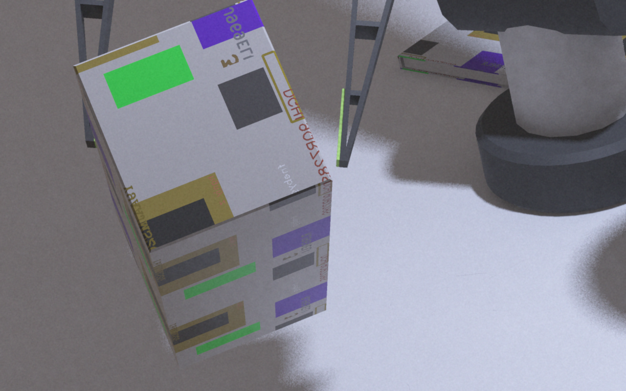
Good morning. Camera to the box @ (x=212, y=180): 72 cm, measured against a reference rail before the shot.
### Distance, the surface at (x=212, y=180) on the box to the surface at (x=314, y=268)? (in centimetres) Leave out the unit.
11.4

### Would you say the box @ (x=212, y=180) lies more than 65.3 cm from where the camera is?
yes

